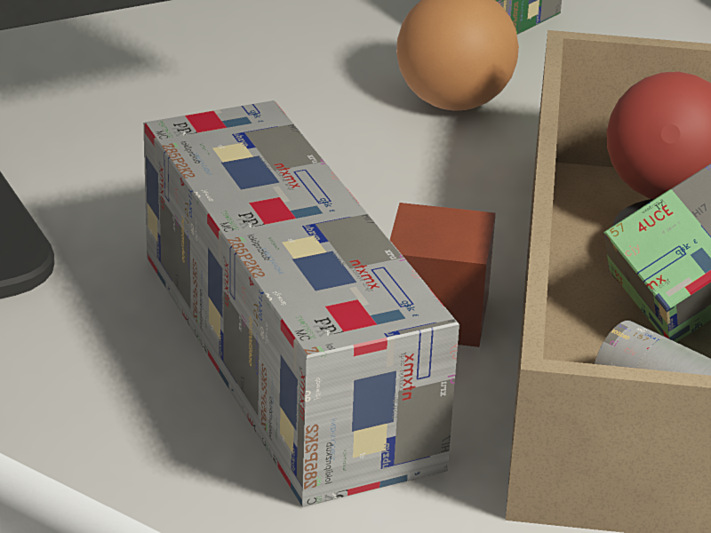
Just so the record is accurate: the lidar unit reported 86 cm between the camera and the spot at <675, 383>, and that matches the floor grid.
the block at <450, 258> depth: 100.4 cm
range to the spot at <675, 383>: 86 cm
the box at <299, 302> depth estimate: 90.2 cm
